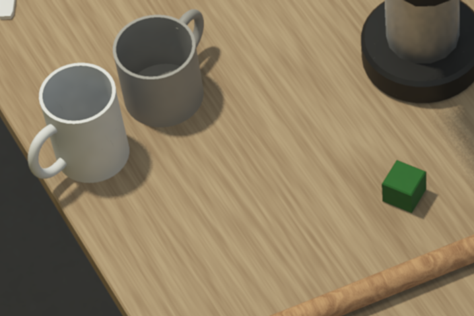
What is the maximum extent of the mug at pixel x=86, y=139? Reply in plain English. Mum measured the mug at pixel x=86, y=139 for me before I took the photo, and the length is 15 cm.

It's 15 cm long.

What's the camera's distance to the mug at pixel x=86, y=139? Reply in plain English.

That's 239 cm.

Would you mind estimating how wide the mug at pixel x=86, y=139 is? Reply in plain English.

10 cm

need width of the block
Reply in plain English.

5 cm wide.

